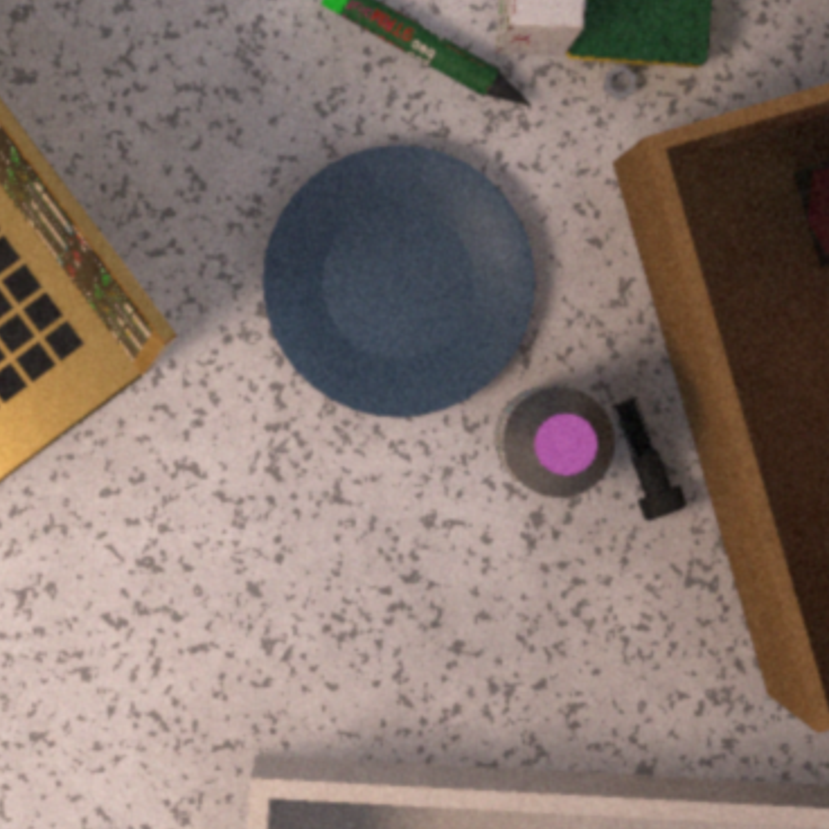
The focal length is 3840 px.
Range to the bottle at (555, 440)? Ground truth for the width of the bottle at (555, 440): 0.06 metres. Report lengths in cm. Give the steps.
True size = 6.0 cm (your figure)
Edges: (496, 441), (613, 441)
Apparent size = 613 - 496 = 117 px
Distance = focal length · true size / apparent size = 3840 · 6.0 / 117 = 196.9 cm
